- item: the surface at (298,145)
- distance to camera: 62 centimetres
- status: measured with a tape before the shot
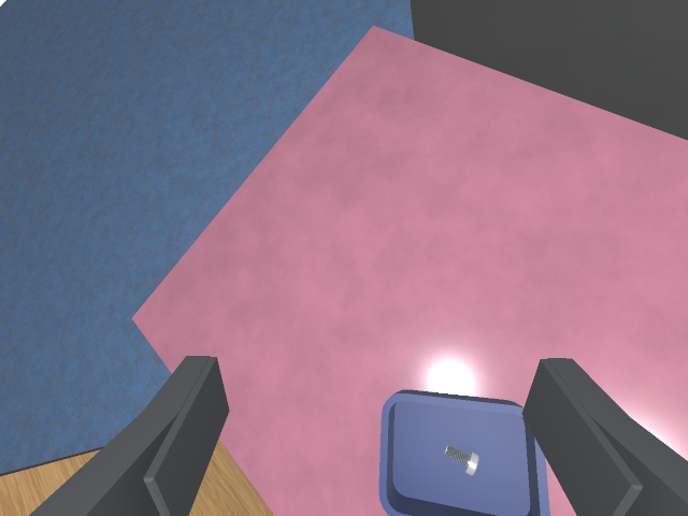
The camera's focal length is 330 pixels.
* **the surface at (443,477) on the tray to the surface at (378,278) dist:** 26.8 centimetres
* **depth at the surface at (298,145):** 62 centimetres
